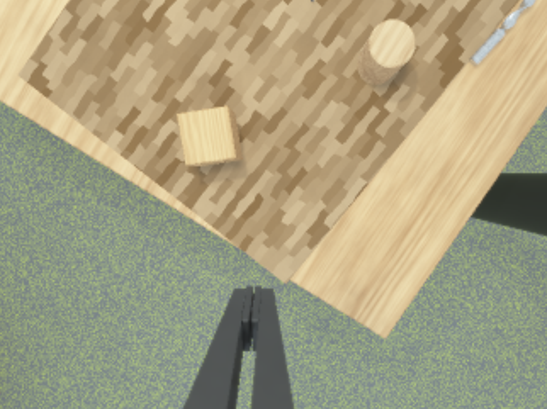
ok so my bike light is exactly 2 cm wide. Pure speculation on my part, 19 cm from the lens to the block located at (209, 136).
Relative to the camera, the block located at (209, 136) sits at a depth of 36 cm.
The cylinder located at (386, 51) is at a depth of 33 cm.
